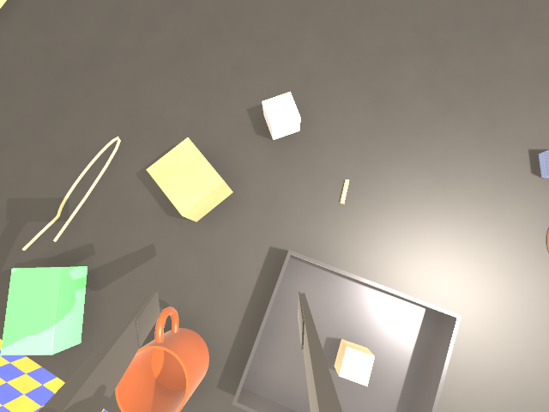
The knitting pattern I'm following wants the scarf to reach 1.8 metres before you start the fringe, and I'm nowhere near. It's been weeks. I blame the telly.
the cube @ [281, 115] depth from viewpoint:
0.436 metres
